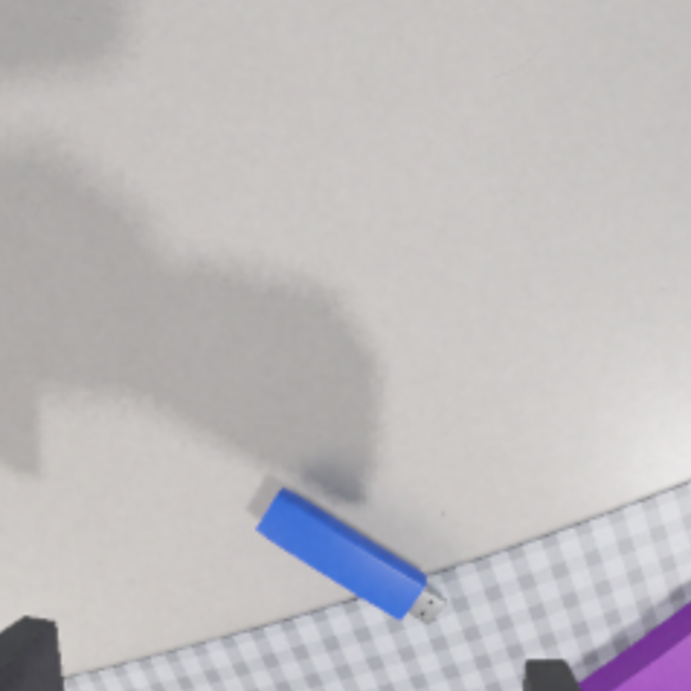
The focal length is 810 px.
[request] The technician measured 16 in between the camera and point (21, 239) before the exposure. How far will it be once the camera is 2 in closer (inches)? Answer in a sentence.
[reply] That comes to 14 in.
